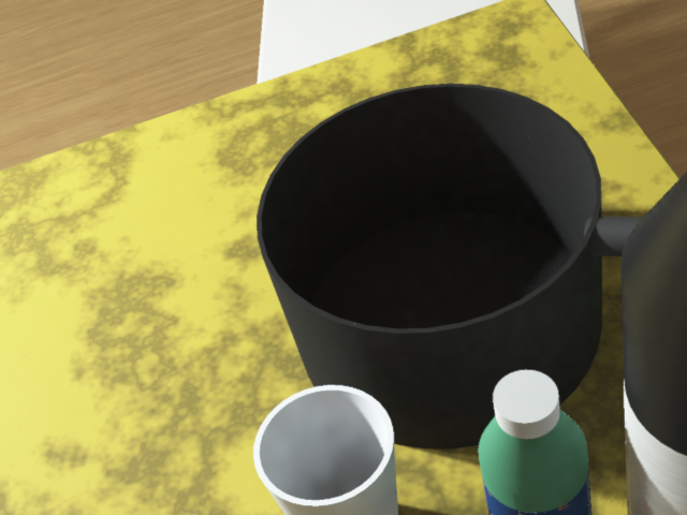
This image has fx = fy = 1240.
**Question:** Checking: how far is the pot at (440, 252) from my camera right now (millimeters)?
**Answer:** 835

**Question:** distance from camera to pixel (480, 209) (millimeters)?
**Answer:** 850

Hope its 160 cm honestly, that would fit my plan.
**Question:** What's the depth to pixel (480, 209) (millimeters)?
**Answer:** 850

